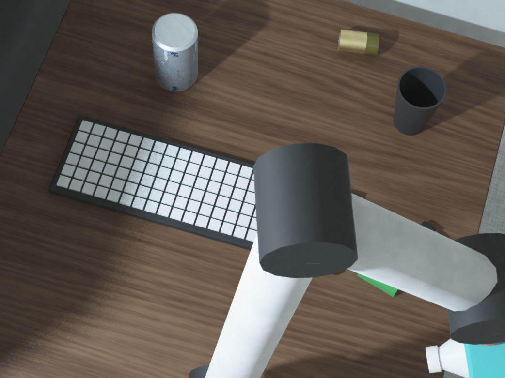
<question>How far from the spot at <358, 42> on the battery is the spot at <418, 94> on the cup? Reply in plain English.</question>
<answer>I get 13 centimetres.</answer>
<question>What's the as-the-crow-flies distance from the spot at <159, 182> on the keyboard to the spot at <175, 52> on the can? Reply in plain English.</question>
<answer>Roughly 19 centimetres in a straight line.</answer>
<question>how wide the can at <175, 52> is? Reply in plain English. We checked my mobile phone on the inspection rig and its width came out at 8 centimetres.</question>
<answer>It measures about 6 centimetres.</answer>
